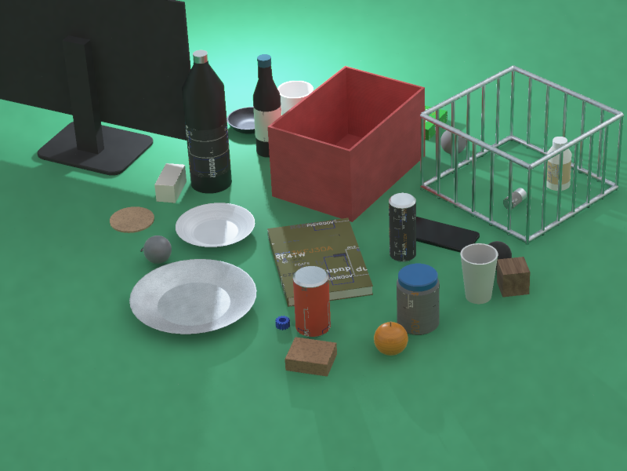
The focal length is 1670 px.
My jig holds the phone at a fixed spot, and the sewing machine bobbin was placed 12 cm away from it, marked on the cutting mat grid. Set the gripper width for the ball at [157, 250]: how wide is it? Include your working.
Distance ~ 330.6 cm
Edges: (143, 249), (171, 249)
Size in pixels = 171 - 143 = 28 px
Physical size = distance * size in pixels / focal length = 330.6 * 28 / 1670 = 5.5 cm
